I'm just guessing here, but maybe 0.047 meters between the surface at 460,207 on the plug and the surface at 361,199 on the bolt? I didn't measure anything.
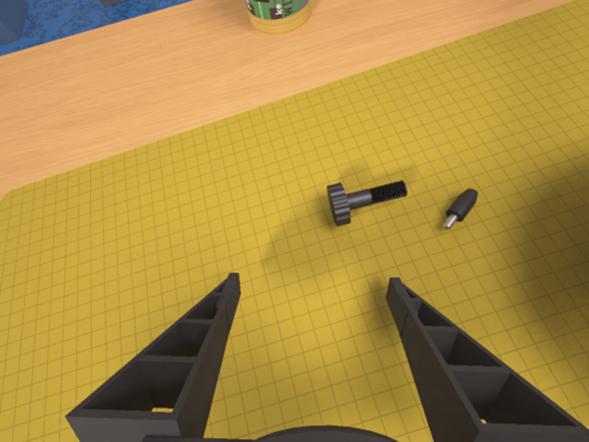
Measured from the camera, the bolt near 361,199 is 0.183 meters away.
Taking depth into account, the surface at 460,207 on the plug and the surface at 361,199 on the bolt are 0.064 meters apart.
